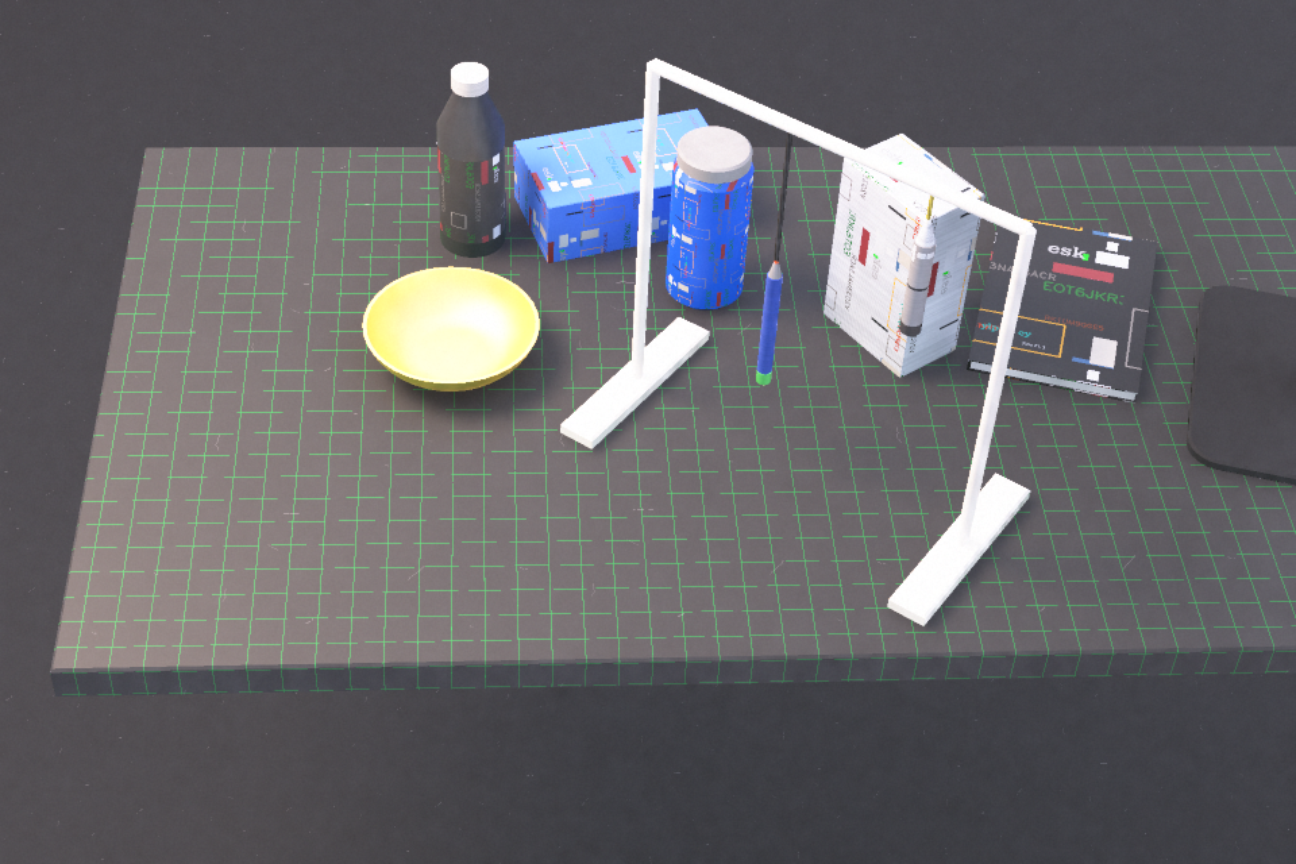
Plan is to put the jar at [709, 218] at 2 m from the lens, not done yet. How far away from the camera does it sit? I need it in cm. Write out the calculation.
Real span: about 6.3 cm
Endpoints: (669, 215), (749, 220)
Apparent span = sqrt((749 - 669)^2 + (220 - 215)^2) = 80 px
Focal length: about 2120 px
Depth = focal length * real span / apparent span = 2120 * 6.3 / 80 = 166.9 cm
